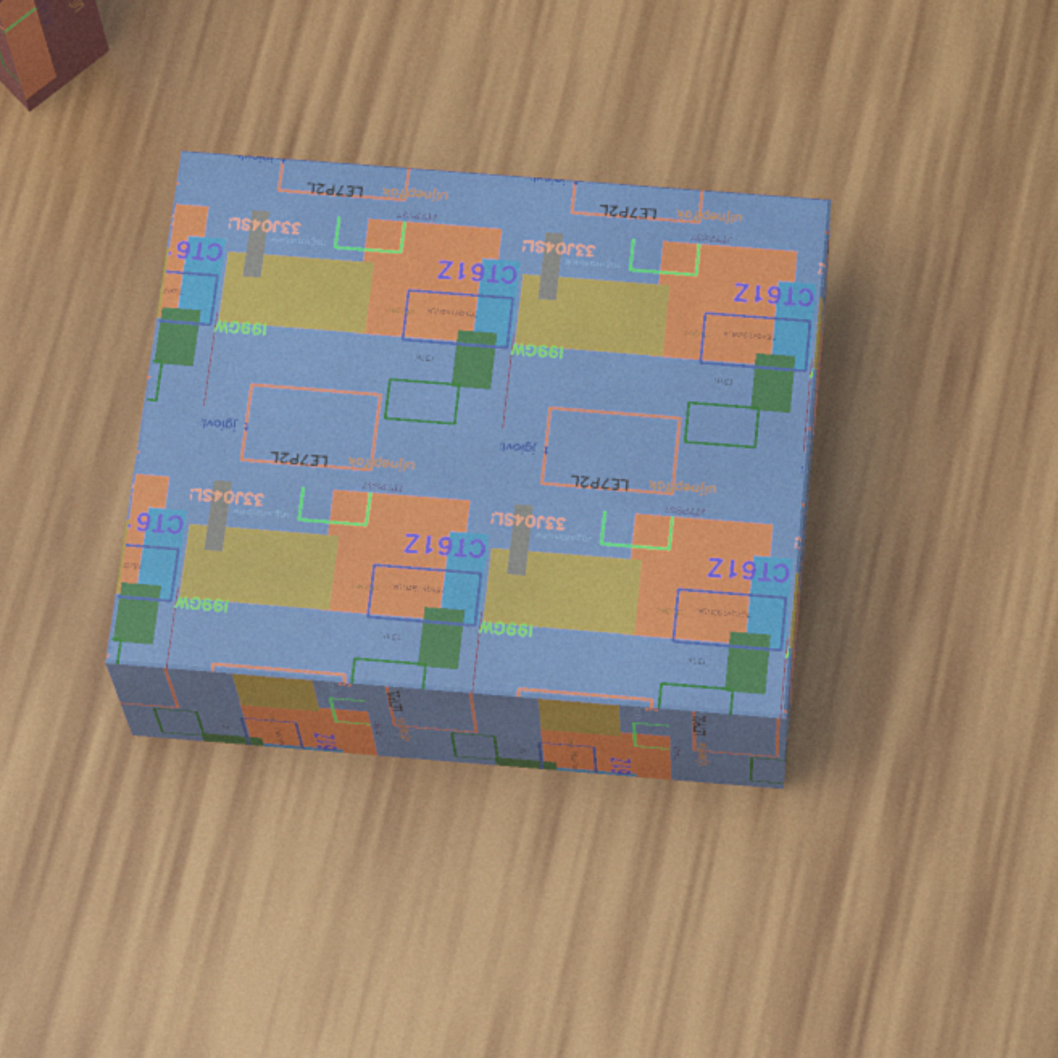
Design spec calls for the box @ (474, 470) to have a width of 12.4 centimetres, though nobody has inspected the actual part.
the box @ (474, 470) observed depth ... 107.8 centimetres
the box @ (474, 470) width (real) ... 16.8 centimetres
